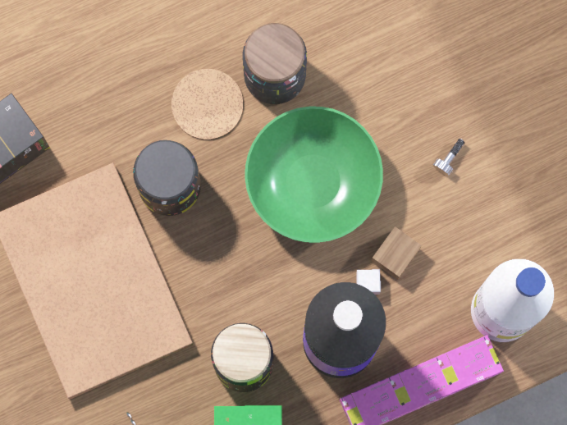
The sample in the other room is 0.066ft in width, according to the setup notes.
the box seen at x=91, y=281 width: 0.5ft.
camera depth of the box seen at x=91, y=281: 8.6ft.
